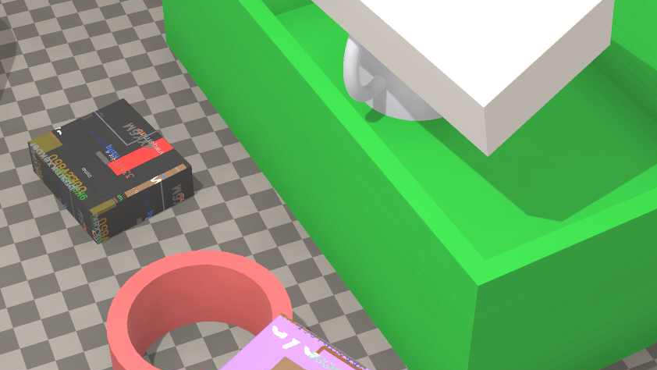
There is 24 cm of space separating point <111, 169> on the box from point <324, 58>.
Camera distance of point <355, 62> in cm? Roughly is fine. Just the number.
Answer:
102
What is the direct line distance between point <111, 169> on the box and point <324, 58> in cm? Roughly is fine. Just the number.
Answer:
24
